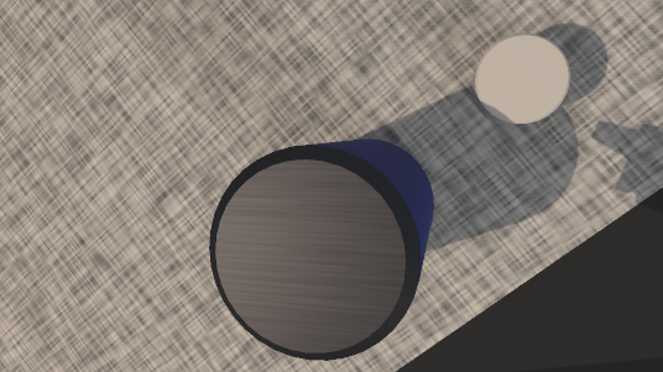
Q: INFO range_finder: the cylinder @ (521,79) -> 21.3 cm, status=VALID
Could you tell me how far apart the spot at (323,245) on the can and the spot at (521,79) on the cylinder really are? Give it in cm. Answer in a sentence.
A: Taking depth into account, the spot at (323,245) on the can and the spot at (521,79) on the cylinder are 11.3 centimetres apart.
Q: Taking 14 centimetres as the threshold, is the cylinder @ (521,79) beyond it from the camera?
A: yes
